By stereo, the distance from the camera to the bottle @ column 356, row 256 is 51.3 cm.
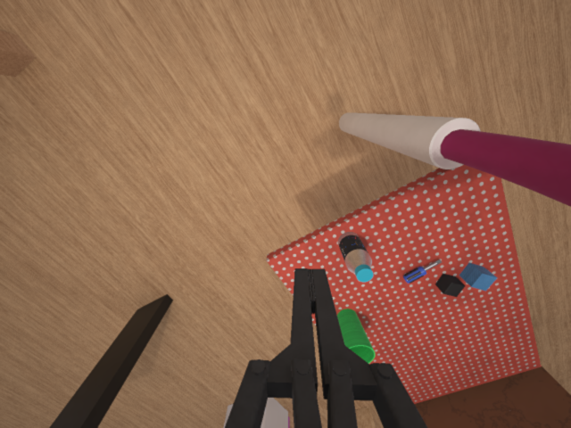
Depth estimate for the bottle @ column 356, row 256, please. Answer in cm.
51.3 cm.

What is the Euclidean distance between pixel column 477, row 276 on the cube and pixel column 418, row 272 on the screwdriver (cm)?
About 14.5 cm.

